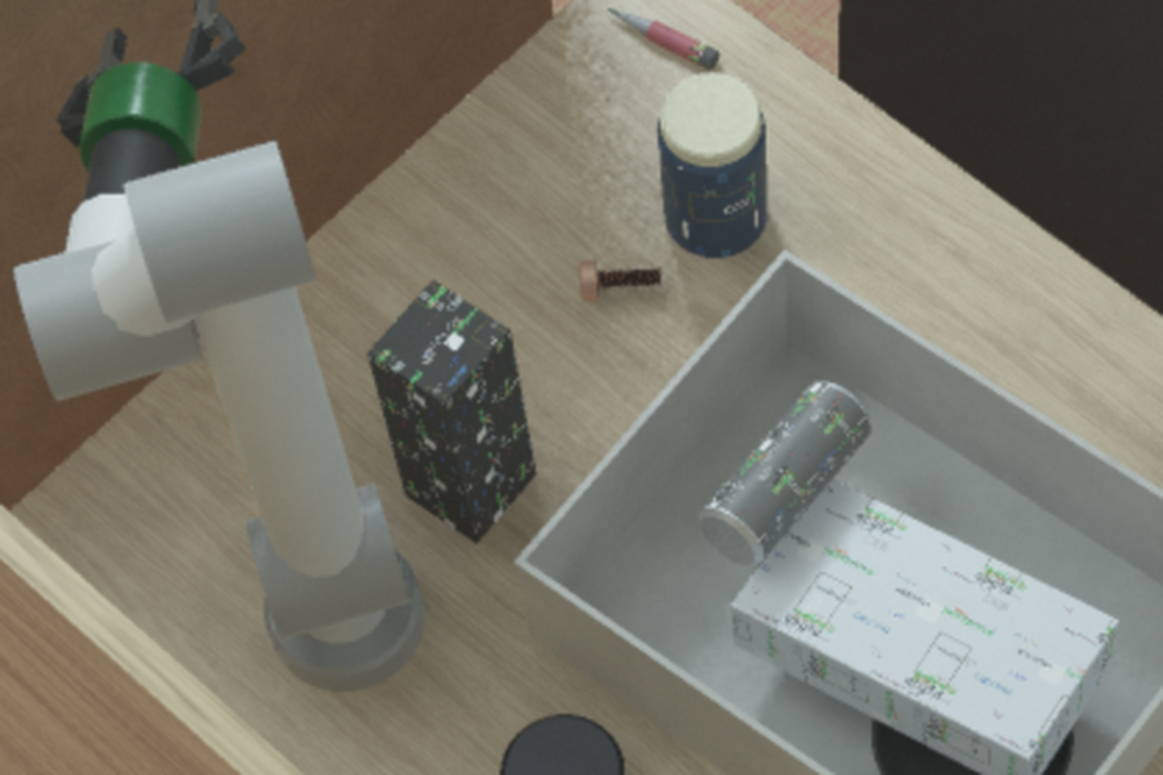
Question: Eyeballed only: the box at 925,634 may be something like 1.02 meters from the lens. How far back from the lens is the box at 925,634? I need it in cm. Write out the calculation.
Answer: True size ~ 23.3 cm
Endpoints: (773, 553), (1081, 713)
Size in pixels = sqrt((1081 - 773)**2 + (713 - 553)**2) = 347 px
Focal length ~ 3050 px
Depth = focal length * true size / size in pixels = 3050 * 23.3 / 347 = 204.8 cm
